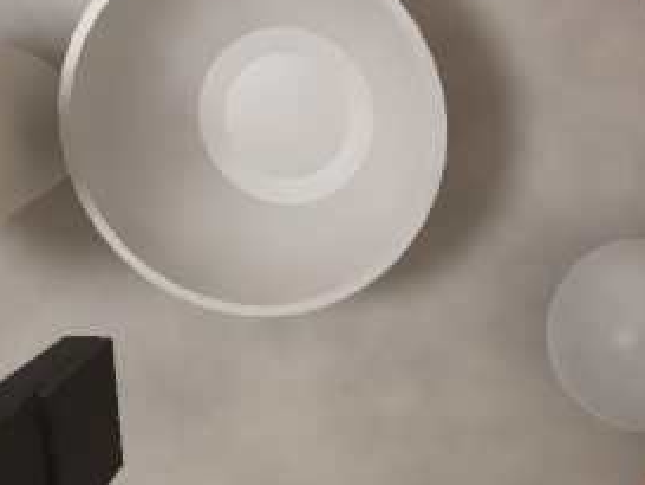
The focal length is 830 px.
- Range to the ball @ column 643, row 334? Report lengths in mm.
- 209 millimetres
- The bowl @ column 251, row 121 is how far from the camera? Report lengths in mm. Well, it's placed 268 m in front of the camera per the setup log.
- I think there's been a mix-up: it looks like 268 millimetres, not 268 m.
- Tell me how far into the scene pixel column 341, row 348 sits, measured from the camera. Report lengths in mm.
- 285 millimetres
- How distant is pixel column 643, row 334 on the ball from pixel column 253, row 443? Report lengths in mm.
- 147 millimetres
